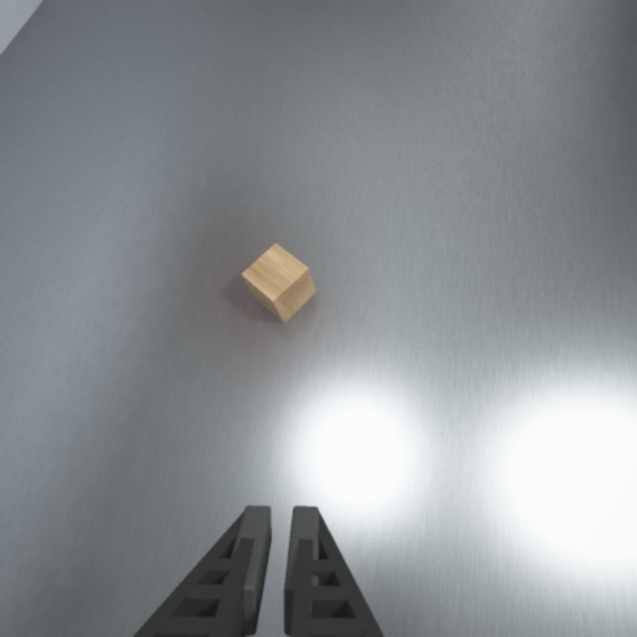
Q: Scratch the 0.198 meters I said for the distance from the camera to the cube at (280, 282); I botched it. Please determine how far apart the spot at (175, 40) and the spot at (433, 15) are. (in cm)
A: 33.4
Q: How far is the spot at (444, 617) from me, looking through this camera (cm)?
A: 24.2
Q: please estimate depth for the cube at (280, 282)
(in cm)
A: 31.6
